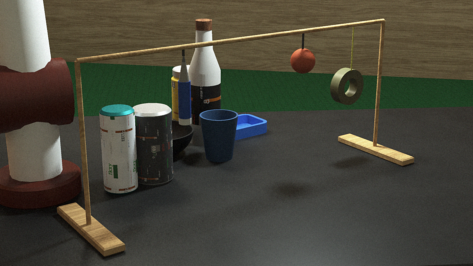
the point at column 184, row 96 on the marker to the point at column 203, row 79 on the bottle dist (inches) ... 10.9
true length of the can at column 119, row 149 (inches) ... 5.5
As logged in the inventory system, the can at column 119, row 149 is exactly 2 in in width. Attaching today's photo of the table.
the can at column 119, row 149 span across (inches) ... 2
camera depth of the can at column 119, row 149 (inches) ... 39.9
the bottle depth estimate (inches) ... 47.8
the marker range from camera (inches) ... 37.3
